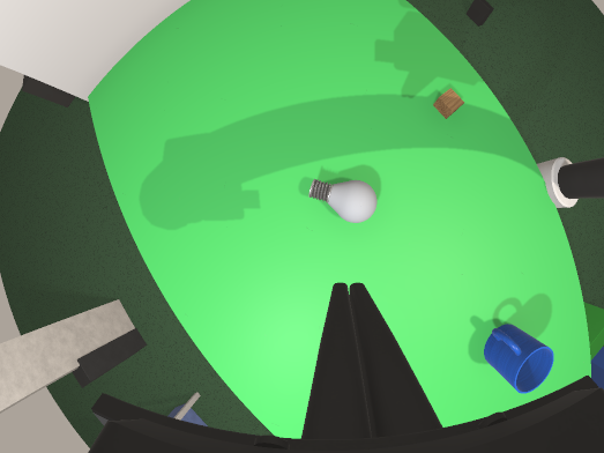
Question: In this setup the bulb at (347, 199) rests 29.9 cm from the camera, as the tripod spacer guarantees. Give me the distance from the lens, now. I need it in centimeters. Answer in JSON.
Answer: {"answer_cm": 29.9}

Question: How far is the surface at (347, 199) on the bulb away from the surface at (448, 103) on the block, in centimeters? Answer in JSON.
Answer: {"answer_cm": 21}

